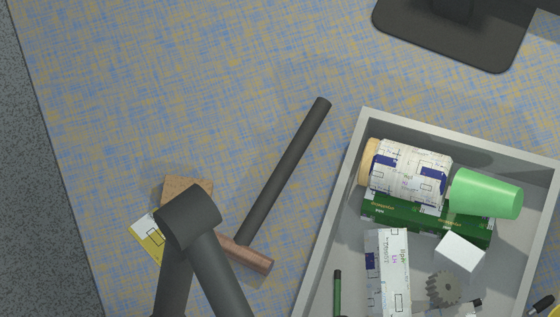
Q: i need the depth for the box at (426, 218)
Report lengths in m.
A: Measured from the camera, the box at (426, 218) is 3.4 m away.
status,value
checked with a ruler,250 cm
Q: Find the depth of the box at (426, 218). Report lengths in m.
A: The z-distance from the camera to the box at (426, 218) is 2.5 m.
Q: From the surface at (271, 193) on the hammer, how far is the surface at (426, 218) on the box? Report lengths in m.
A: The direct distance between the surface at (271, 193) on the hammer and the surface at (426, 218) on the box works out to 0.16 m.
